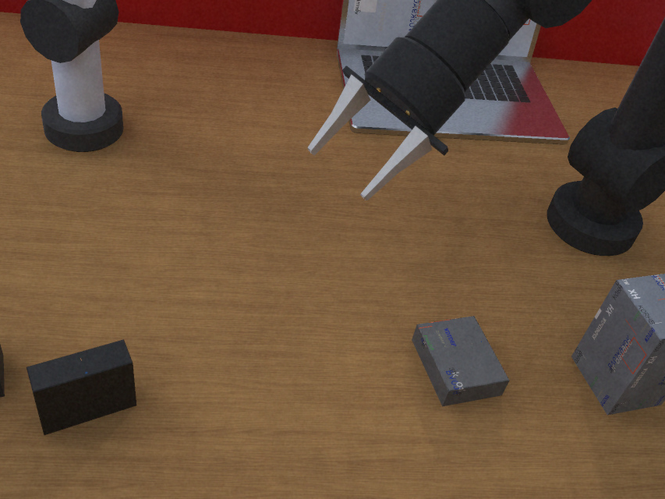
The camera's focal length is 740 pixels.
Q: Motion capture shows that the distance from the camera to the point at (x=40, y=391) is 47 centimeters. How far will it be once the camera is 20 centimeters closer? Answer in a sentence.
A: That comes to 27 centimeters.
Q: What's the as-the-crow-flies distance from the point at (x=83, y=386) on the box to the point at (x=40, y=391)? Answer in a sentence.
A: It comes to 2.8 centimeters.
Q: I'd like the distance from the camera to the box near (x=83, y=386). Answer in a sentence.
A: The camera is 48.6 centimeters from the box near (x=83, y=386).
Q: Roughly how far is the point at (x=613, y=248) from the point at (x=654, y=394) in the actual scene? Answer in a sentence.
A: I get 17.4 centimeters.
